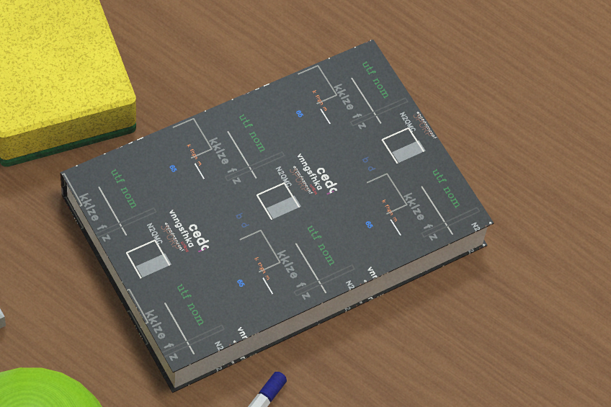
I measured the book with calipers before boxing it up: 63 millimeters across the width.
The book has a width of 63 millimeters.
